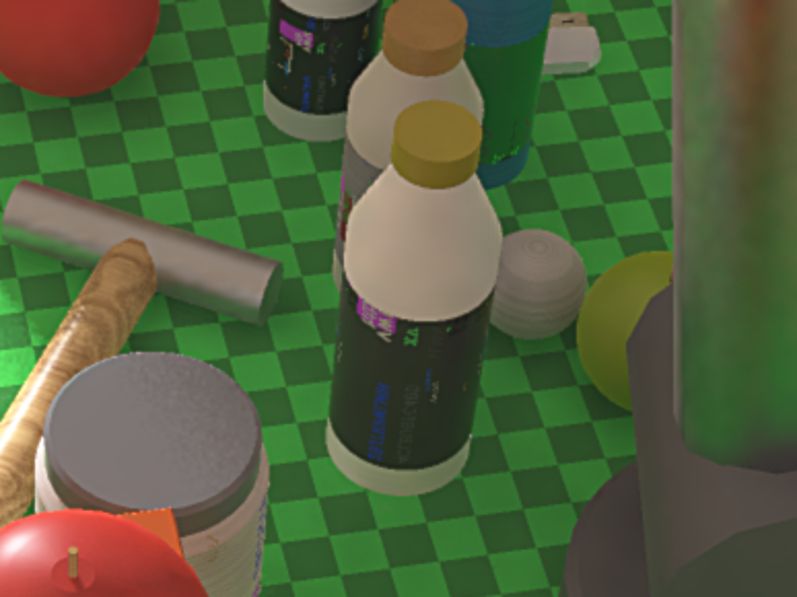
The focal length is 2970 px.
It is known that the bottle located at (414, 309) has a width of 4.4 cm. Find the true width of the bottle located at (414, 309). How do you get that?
Actual span ≈ 4.4 cm (given)
No estimate is needed, so the answer is 4.4 cm.
